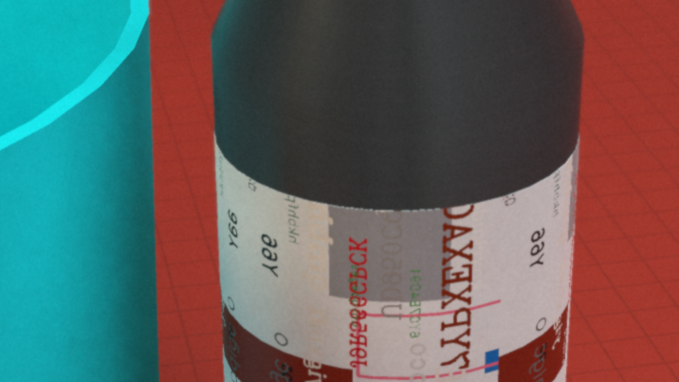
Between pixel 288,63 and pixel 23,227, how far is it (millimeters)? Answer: 50 millimetres
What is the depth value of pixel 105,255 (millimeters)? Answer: 296 millimetres
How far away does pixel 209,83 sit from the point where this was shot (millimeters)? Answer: 518 millimetres
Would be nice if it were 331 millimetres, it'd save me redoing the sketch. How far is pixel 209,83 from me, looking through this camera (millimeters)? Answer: 518 millimetres
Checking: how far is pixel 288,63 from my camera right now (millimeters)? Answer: 252 millimetres
